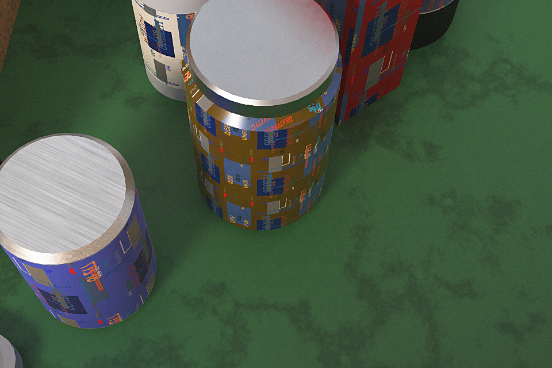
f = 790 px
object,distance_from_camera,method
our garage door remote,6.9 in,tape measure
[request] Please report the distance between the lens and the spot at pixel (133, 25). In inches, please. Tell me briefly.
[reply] That's 22.9 in.
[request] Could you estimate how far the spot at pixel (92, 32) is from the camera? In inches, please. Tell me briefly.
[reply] Depth: 22.8 in.
